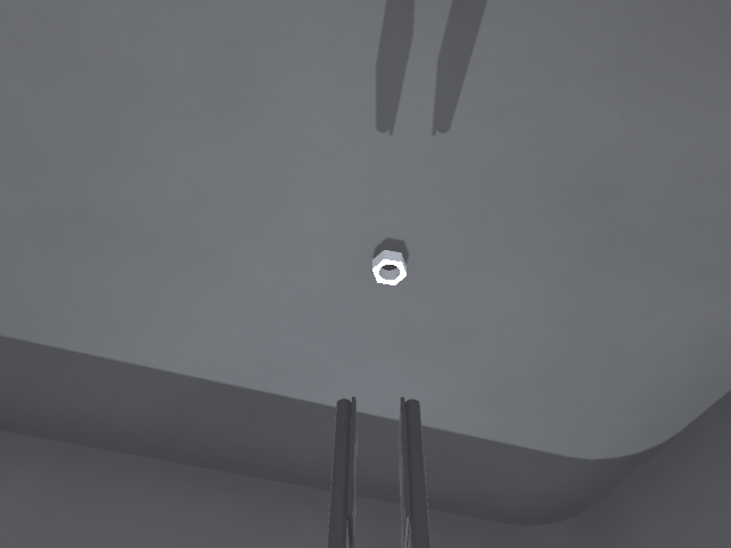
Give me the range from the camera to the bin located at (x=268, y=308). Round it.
19 cm
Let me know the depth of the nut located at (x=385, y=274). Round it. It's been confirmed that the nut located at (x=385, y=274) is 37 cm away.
37 cm
